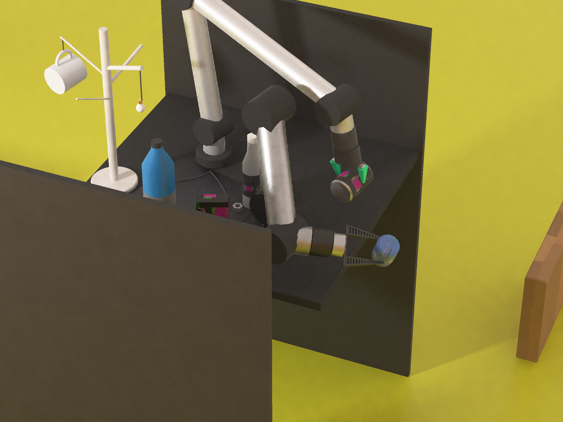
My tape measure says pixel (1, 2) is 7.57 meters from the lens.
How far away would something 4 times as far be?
30.28 meters

